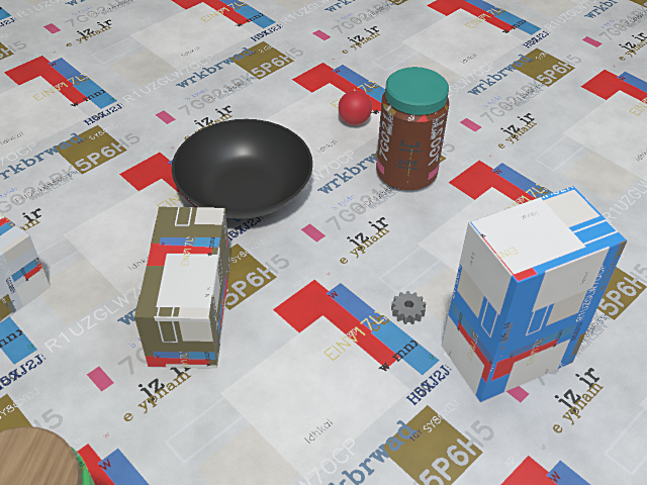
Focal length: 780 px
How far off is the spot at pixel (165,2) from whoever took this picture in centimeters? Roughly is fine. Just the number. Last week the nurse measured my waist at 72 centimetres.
109

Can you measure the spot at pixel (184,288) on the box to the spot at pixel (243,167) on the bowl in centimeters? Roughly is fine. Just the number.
24

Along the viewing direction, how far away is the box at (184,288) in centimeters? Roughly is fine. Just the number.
66

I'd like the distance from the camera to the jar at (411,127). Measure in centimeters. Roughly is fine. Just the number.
78

